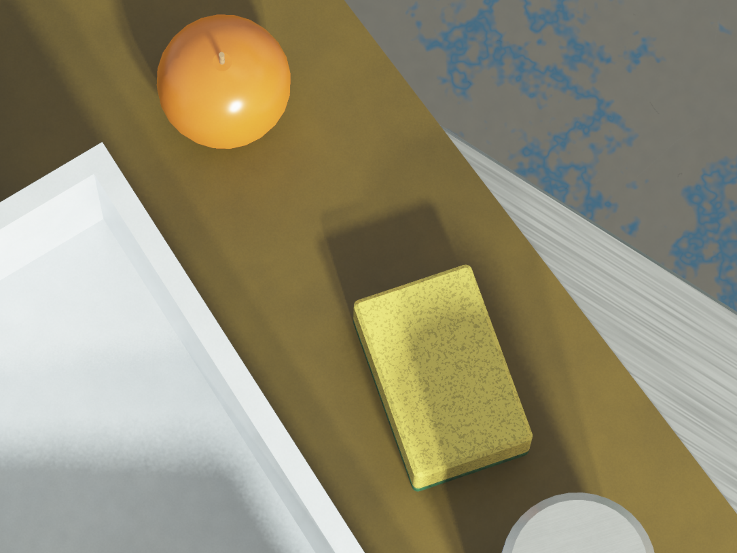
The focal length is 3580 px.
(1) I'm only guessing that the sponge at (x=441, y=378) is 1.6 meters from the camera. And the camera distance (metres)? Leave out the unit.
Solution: 1.62
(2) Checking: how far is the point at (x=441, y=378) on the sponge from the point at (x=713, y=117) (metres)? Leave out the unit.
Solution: 0.81
